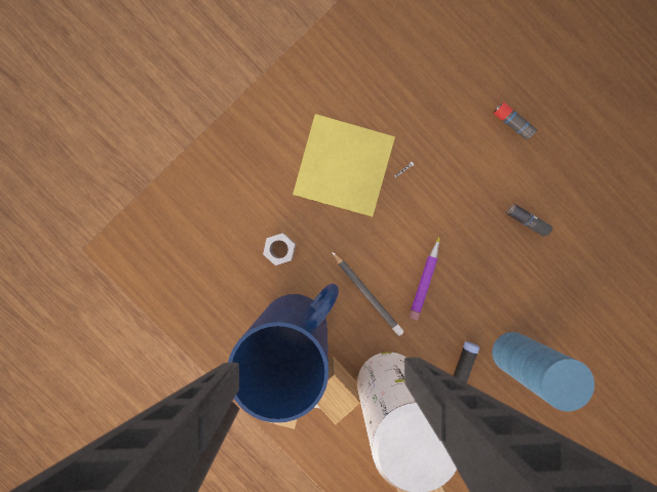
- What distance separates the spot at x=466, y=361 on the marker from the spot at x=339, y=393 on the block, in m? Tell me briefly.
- Looks like 0.152 meters.
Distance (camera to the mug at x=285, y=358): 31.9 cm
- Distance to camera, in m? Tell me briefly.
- 0.319 meters.
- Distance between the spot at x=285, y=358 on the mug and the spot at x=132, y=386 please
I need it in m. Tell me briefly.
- 1.039 meters
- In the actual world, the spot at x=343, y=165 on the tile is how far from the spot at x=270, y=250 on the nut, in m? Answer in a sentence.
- I get 0.13 meters.
